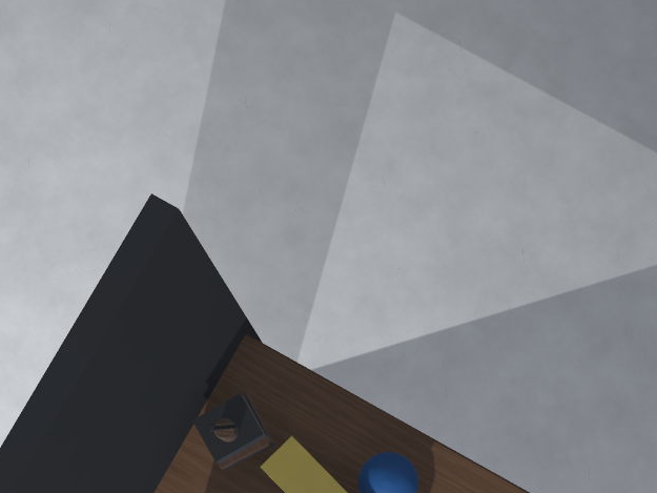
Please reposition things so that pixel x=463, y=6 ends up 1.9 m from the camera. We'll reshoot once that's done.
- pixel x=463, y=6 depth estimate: 2.27 m
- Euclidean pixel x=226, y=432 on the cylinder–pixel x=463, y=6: 1.05 m
